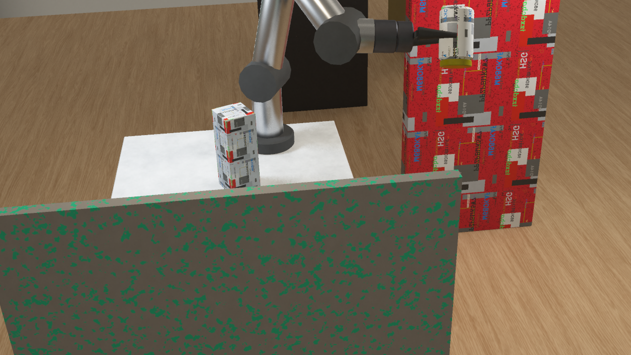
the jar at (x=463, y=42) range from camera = 5.7 feet
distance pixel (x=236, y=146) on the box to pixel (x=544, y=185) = 6.7 feet
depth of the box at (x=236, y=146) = 5.8 feet
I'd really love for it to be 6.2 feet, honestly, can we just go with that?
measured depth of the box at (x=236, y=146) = 5.8 feet
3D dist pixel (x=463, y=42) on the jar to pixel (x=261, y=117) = 1.8 feet
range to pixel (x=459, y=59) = 5.8 feet
